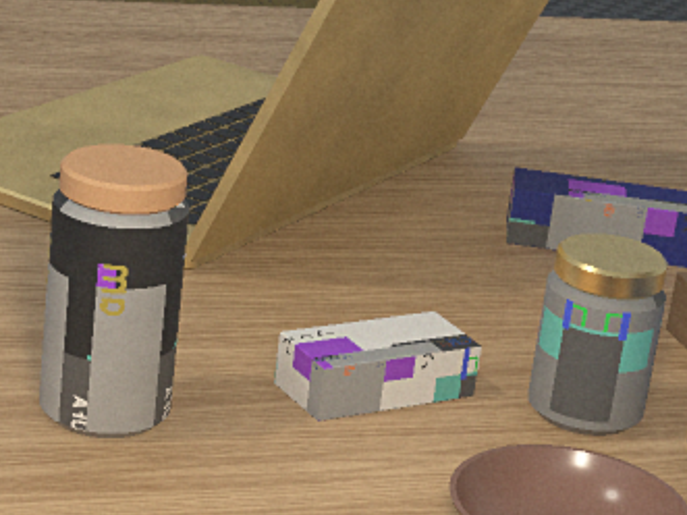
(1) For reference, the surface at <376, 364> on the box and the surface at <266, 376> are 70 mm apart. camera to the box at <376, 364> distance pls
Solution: 1070 mm
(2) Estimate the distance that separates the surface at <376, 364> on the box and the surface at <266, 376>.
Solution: 70 mm
